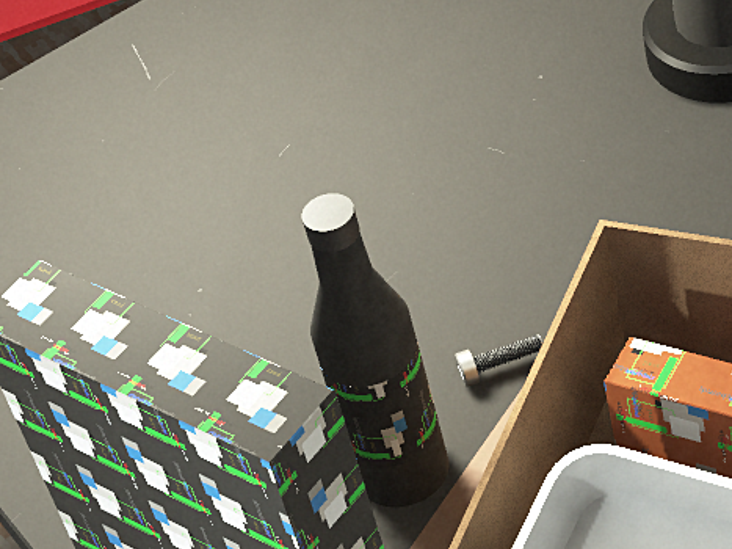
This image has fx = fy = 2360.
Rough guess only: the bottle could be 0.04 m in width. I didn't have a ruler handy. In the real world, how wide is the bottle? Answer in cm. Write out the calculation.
Depth: about 139.1 cm
Endpoints: (320, 363), (414, 335)
Size in the image = sqrt((414 - 320)^2 + (363 - 335)^2) = 98 px
True size = depth * size in the image / focal length = 139.1 * 98 / 2360 = 5.8 cm
